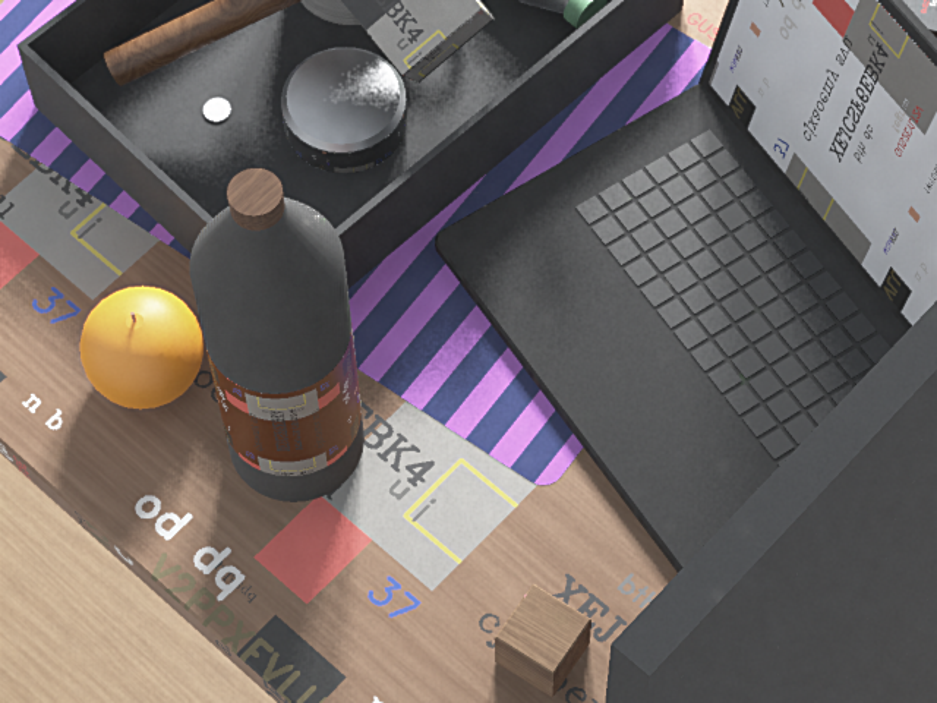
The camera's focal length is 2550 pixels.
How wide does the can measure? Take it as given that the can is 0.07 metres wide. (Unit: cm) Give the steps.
Physical size = 7.0 cm (given)
There's nothing to calculate: the width is 7.0 cm.
